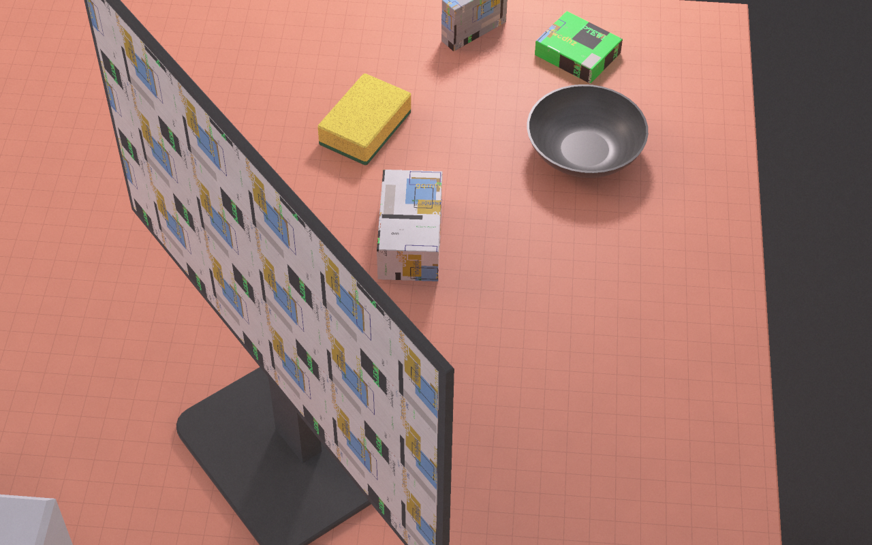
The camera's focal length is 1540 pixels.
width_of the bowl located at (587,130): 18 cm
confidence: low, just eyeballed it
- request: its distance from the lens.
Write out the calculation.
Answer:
True size ≈ 15.4 cm
Opposite edges: (527, 131), (648, 131)
Size in pixels = 648 − 527 = 121 px
Distance from the camera = focal length × true size ÷ size in pixels = 1540 × 15.4 ÷ 121 = 196.0 cm
